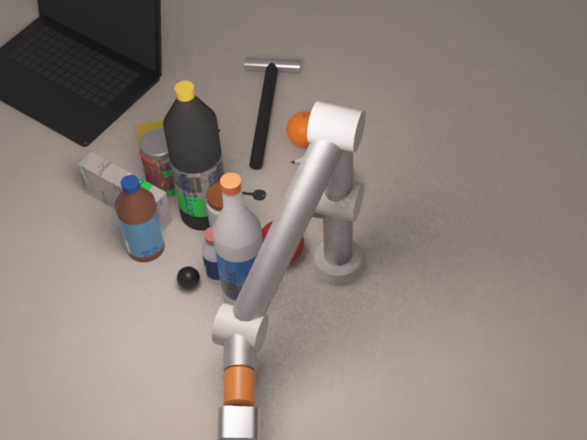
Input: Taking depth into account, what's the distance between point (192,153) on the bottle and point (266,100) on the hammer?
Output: That's roughly 0.4 m.
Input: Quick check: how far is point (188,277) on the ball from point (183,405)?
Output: 0.2 m
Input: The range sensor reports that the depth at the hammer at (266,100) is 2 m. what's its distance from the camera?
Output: The camera is 2 m from the hammer at (266,100).
